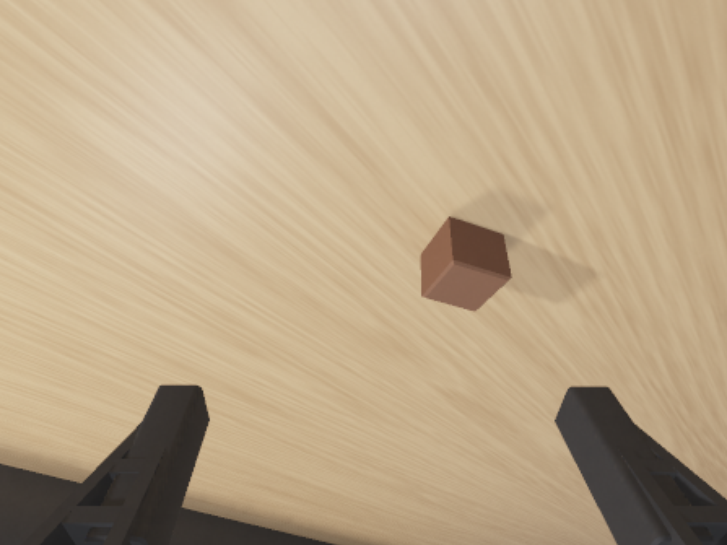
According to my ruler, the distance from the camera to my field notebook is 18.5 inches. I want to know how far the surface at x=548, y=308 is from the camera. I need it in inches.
9.7

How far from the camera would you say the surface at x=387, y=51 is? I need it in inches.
5.6

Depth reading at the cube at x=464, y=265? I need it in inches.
7.1

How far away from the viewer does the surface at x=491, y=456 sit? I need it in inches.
17.9

